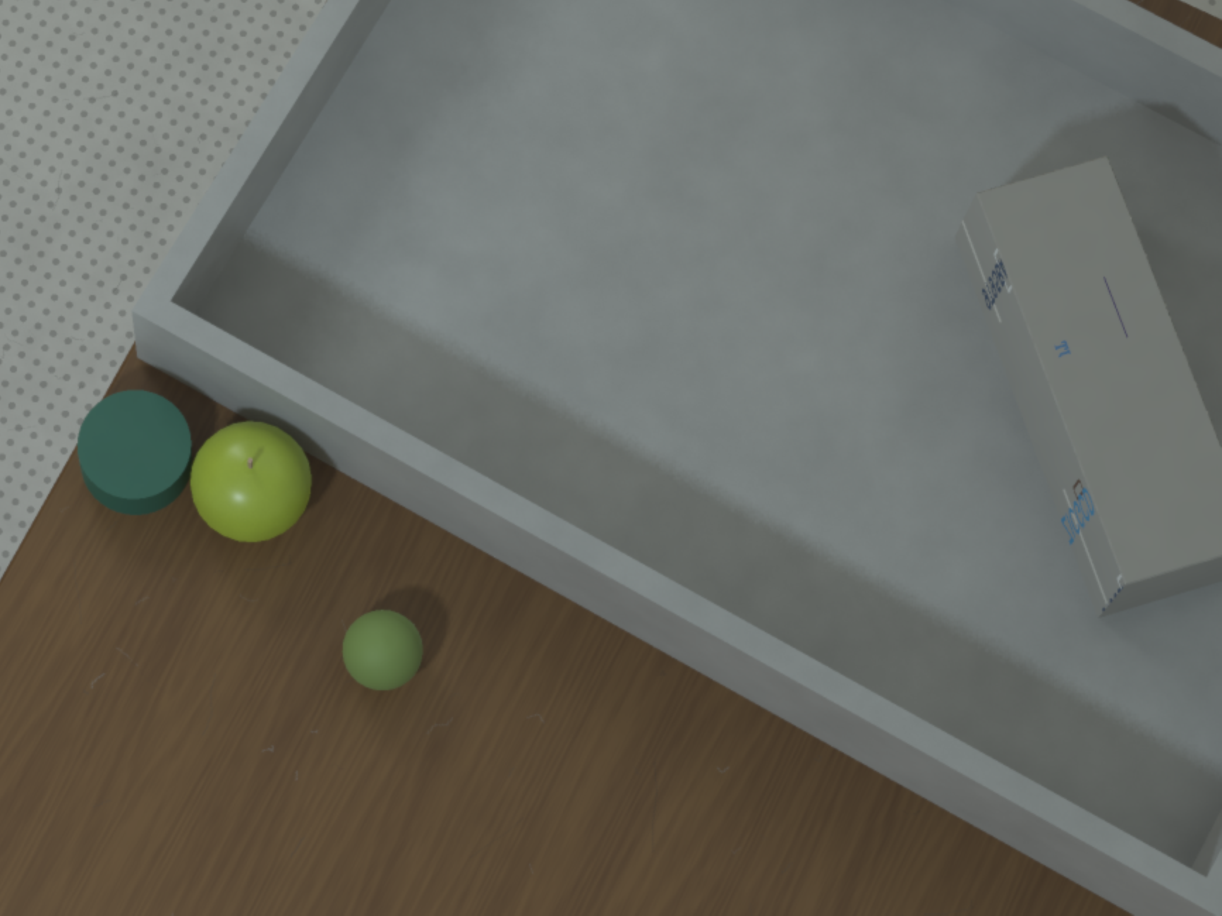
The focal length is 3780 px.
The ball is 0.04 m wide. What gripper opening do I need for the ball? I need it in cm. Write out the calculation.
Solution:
Actual size ~ 4.0 cm (given)
There's nothing to calculate: the width is 4.0 cm.
